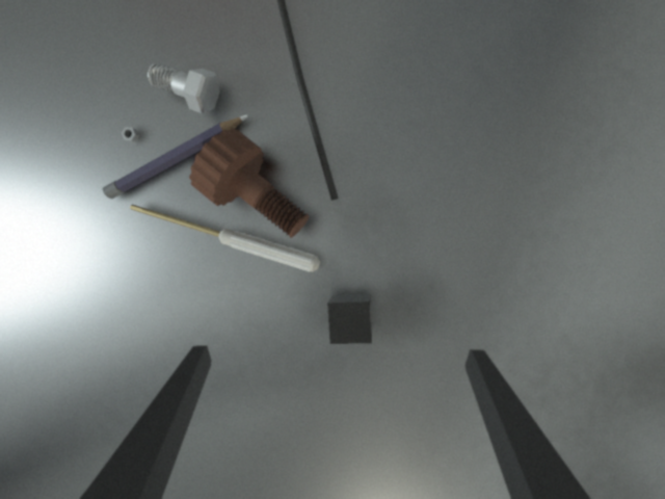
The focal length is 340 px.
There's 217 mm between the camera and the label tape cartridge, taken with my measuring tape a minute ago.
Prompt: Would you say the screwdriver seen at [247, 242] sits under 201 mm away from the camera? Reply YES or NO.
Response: NO

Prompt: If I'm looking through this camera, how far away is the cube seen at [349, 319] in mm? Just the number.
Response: 221

